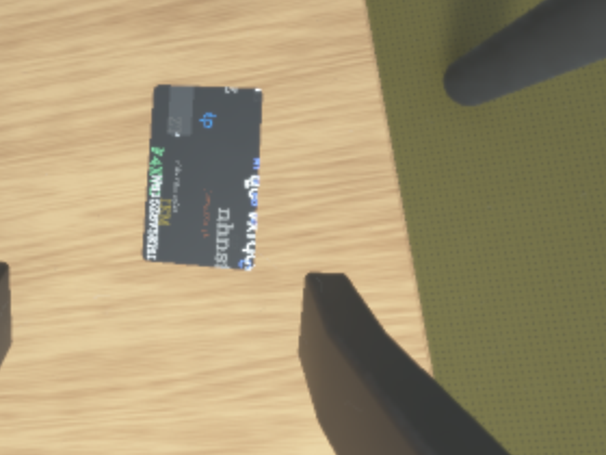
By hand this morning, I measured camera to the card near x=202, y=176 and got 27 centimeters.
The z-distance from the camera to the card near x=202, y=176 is 27 centimeters.
